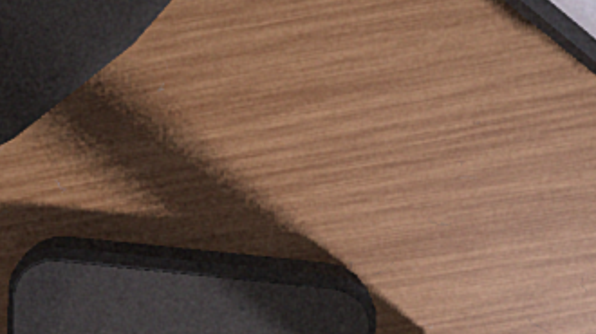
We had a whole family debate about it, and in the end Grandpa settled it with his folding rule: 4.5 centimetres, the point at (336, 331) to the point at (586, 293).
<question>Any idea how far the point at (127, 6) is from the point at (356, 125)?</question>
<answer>~4.3 centimetres</answer>
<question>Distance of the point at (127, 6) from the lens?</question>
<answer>~6.1 centimetres</answer>
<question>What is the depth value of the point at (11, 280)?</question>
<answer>~8.4 centimetres</answer>
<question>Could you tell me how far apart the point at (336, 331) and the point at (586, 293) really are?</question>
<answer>4.5 centimetres</answer>
